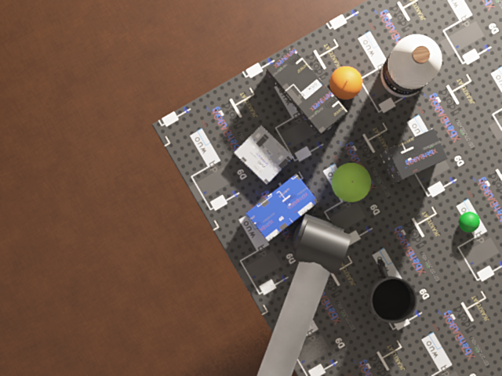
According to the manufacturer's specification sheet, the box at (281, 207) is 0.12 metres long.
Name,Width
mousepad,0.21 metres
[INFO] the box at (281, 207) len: 0.12 metres
